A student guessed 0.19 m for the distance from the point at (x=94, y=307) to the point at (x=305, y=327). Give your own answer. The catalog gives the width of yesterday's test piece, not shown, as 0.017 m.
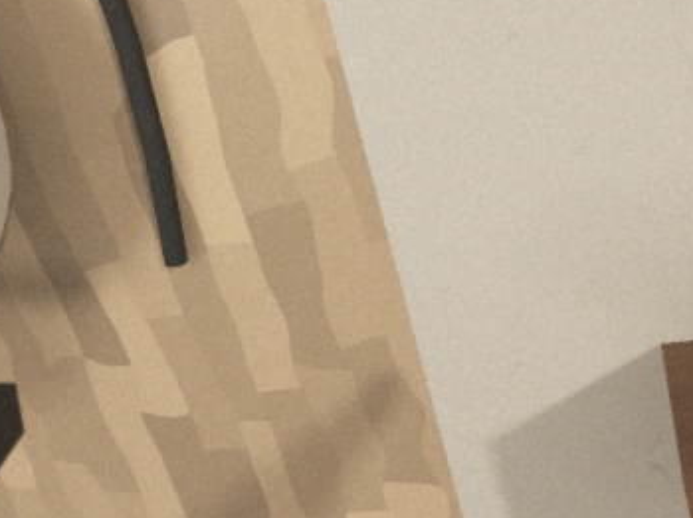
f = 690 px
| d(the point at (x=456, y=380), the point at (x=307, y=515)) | 0.07 m |
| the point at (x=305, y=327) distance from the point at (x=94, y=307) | 0.06 m |
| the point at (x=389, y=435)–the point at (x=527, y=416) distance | 0.04 m |
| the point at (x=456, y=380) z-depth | 0.17 m |
